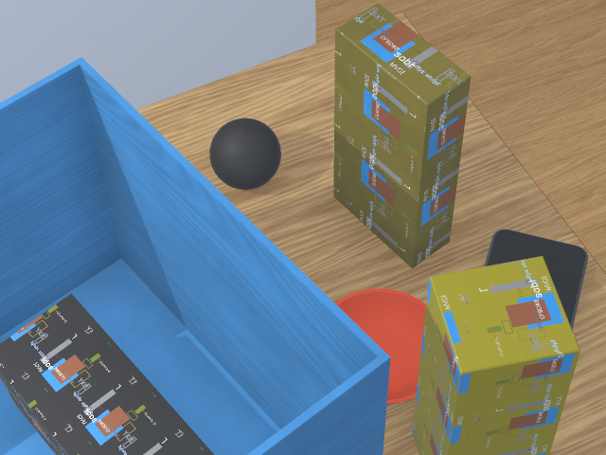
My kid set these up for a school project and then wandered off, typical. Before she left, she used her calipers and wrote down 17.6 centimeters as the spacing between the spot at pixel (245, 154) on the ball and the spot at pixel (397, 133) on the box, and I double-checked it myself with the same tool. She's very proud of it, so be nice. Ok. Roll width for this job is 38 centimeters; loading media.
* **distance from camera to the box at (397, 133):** 105.6 centimeters.
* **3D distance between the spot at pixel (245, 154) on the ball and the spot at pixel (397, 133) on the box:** 17.6 centimeters.
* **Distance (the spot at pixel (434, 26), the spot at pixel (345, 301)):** 163 centimeters.
